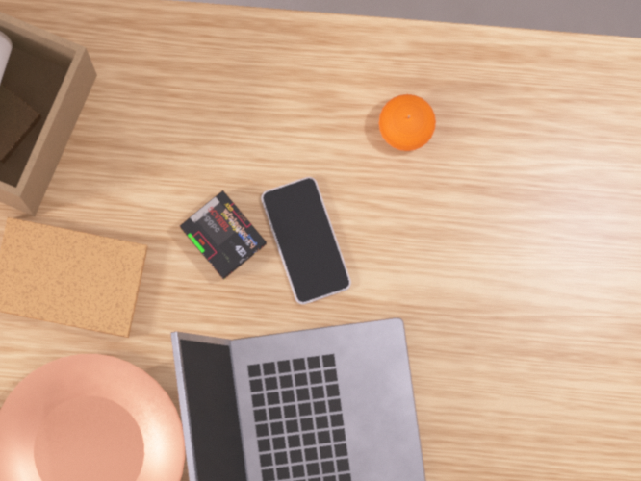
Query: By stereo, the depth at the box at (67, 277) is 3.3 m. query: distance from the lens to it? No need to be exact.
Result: 3.3 m
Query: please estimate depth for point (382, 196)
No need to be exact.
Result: about 3.3 m
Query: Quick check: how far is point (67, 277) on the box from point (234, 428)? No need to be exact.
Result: about 0.3 m
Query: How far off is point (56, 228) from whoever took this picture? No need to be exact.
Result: about 3.3 m
